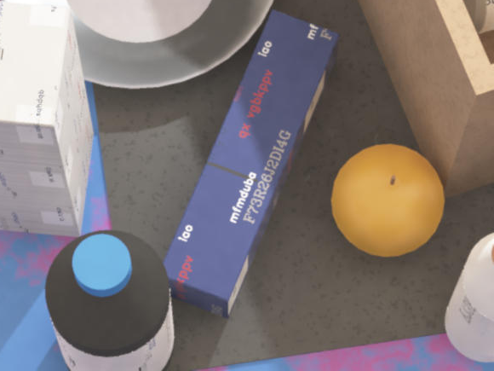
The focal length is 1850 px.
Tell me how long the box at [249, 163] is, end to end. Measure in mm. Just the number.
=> 187
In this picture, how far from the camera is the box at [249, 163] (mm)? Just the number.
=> 1110
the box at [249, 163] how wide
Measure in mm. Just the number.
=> 49
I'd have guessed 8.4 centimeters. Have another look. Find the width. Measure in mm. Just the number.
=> 49
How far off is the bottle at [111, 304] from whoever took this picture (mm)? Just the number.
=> 974
